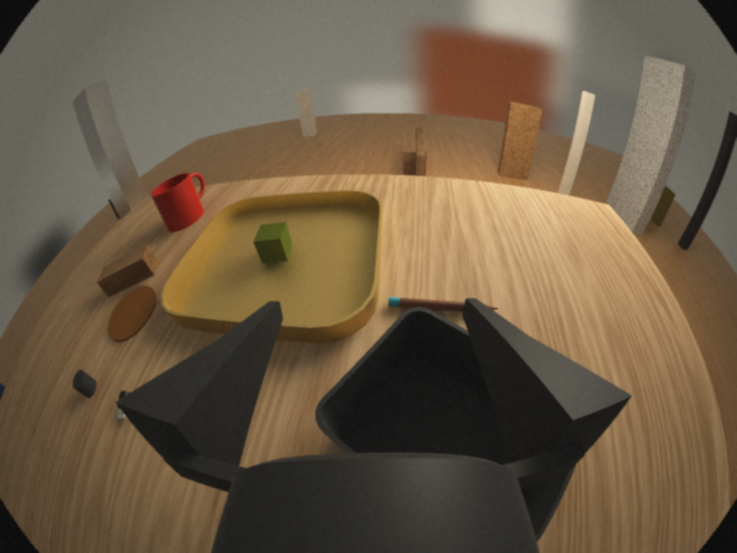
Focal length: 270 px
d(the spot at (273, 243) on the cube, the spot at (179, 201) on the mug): 0.25 m.
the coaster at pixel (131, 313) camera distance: 0.26 m.
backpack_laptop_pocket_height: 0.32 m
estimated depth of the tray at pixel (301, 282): 0.28 m.
